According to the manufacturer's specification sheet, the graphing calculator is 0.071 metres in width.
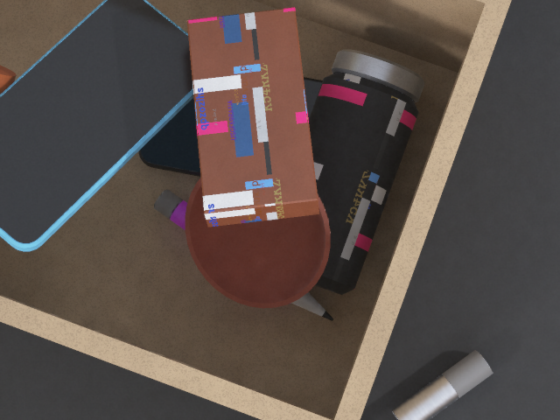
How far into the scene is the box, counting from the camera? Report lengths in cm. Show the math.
Real span ≈ 6.0 cm
Edges: (196, 123), (306, 110)
Apparent span = √((306 - 196)² + (123 - 110)²) = 111 px
Focal length ≈ 1500 px
Depth = focal length × real span / apparent span = 1500 × 6.0 / 111 = 81.1 cm
